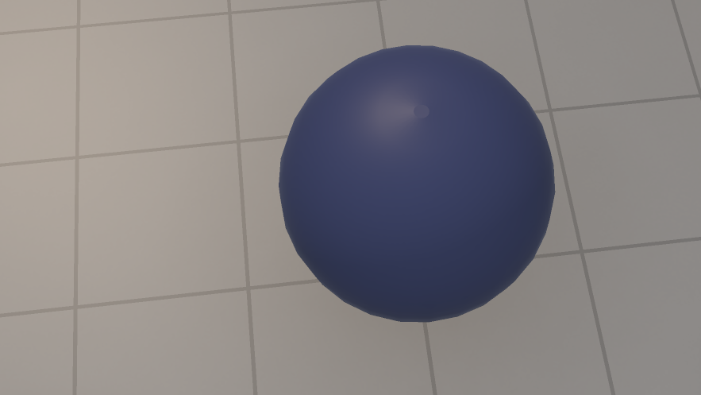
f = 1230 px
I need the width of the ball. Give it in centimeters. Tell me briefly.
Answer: My estimate is 5.4 cm.
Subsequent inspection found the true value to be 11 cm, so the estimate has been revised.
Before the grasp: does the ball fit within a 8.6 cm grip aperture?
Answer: no
